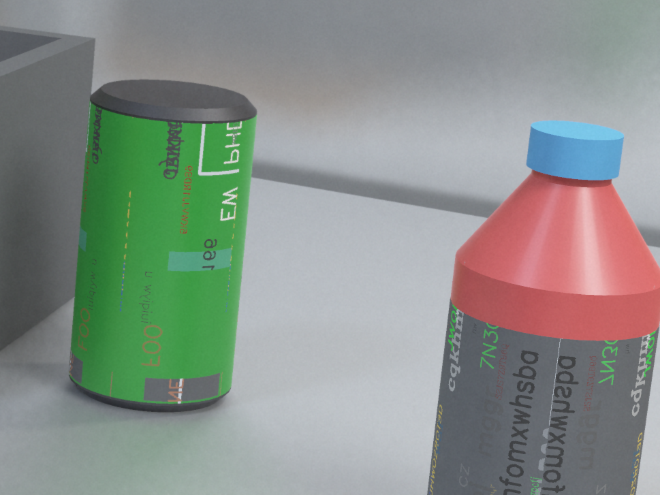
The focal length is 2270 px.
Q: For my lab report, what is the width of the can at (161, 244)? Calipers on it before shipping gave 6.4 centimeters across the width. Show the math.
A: True size = 6.4 cm, as given
There's nothing to calculate: the width is 6.4 cm.
